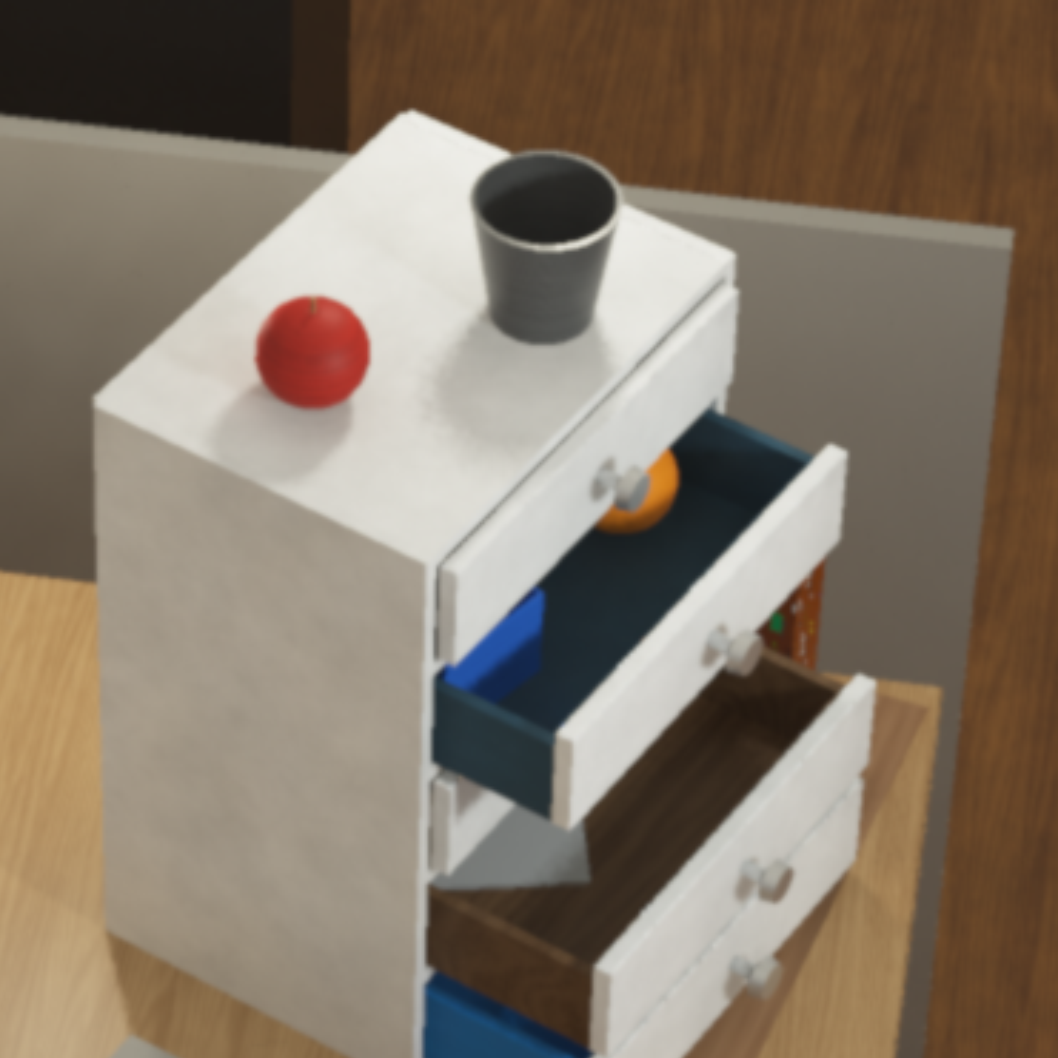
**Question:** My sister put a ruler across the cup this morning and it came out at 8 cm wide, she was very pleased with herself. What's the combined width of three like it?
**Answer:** Going by the figure you gave, it's 24 cm.

